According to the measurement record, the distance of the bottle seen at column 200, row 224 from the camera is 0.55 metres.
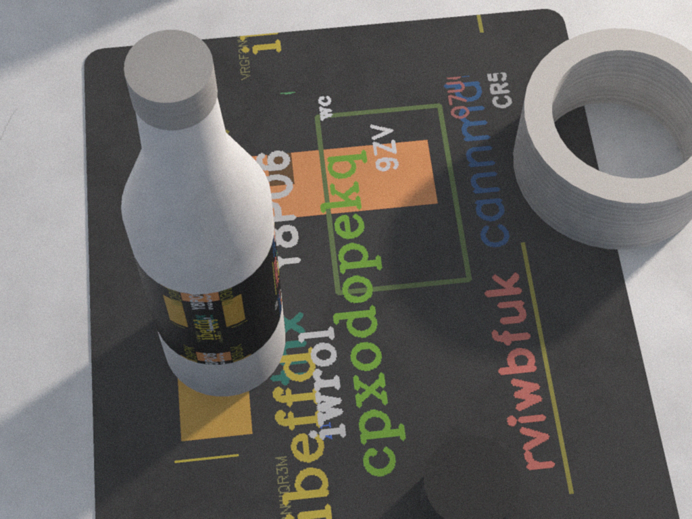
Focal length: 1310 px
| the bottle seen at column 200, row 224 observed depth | 0.55 metres. |
